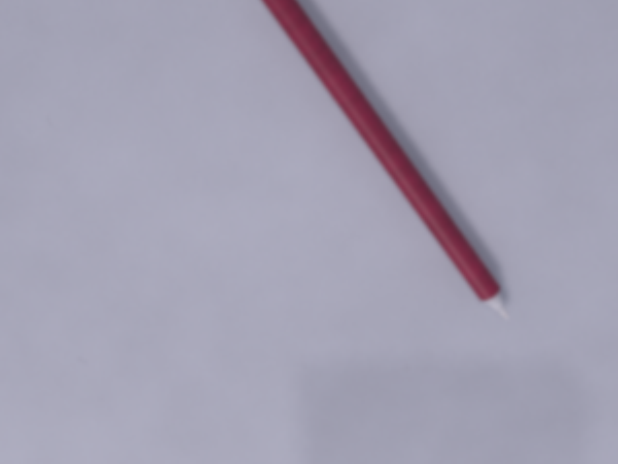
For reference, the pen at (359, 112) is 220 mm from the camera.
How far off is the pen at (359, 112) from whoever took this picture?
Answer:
220 mm.
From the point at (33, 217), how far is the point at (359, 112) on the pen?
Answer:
About 96 mm.
